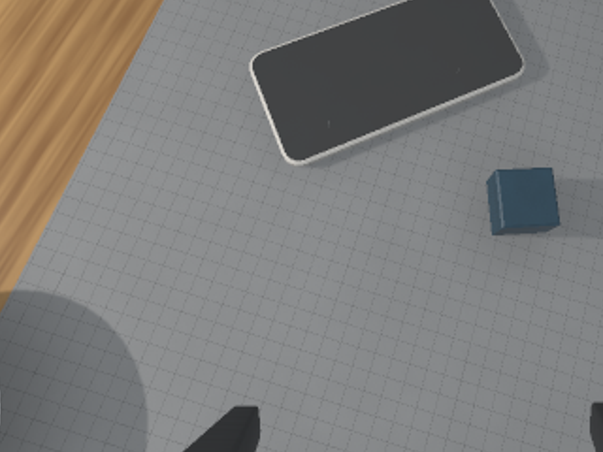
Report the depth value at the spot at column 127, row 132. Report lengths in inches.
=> 13.8 inches
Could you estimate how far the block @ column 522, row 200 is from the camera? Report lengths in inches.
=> 11.2 inches
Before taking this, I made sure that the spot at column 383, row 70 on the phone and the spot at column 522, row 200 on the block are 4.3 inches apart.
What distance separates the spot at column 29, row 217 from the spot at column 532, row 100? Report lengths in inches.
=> 11.1 inches
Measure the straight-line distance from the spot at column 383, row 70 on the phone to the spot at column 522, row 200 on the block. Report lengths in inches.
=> 4.3 inches
